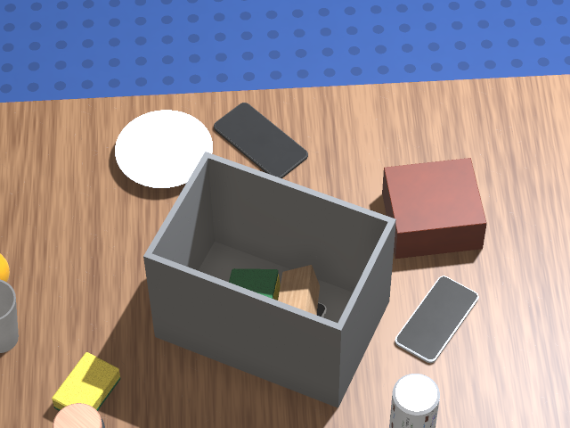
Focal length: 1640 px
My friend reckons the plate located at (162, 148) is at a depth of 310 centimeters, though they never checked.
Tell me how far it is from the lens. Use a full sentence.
The camera sees the plate located at (162, 148) at a depth of 267 centimeters.
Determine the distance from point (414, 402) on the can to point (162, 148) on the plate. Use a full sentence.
Going straight from point (414, 402) on the can to point (162, 148) on the plate covers 66 centimeters.
